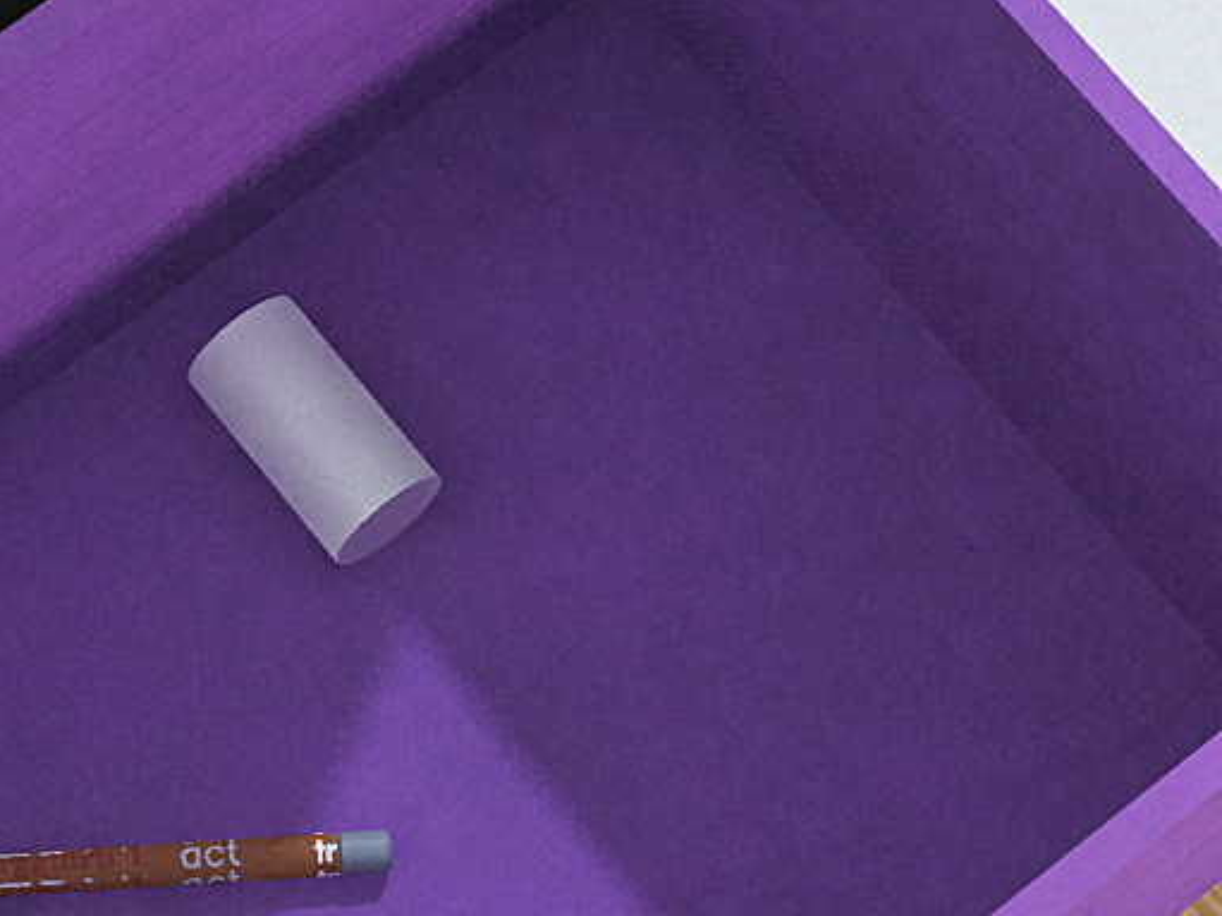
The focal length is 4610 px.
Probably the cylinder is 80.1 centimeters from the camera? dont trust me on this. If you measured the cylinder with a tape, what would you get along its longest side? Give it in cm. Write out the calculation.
Depth: about 102.6 cm
Opposite edges: (230, 326), (398, 532)
Span in pixels = sqrt((398 - 230)^2 + (532 - 326)^2) = 266 px
Physical span = depth * span in pixels / focal length = 102.6 * 266 / 4610 = 5.9 cm
